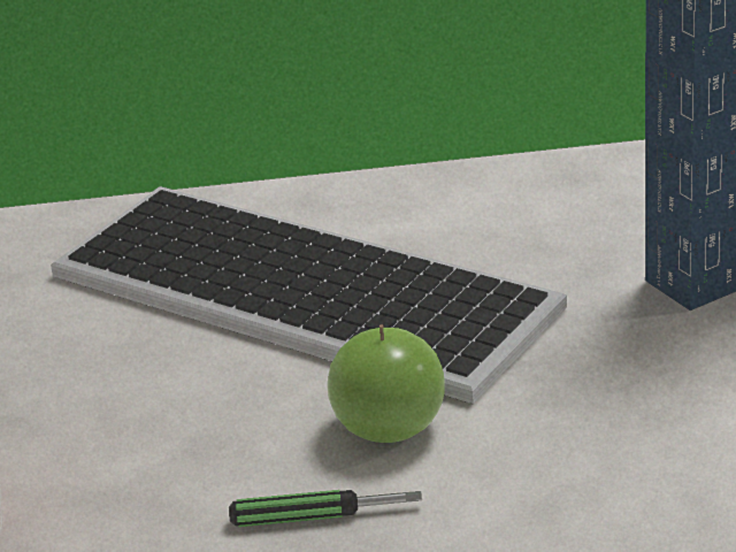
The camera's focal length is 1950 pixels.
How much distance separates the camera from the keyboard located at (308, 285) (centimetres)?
137.2 cm

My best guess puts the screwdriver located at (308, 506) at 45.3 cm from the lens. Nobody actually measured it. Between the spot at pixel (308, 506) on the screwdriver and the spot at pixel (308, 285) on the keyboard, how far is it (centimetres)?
24.5 cm

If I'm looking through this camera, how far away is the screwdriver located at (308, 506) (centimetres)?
116.5 cm

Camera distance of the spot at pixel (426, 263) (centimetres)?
138.6 cm

